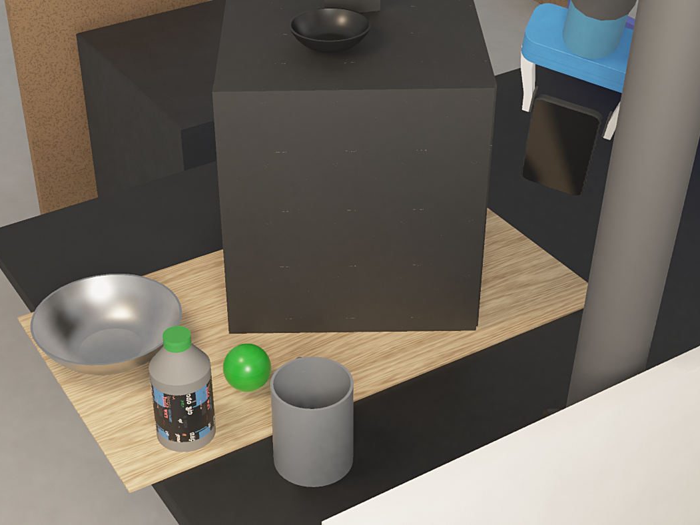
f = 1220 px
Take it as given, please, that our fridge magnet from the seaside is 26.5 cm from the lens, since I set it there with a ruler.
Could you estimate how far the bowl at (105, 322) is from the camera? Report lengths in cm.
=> 153.1
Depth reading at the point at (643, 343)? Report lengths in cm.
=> 106.5
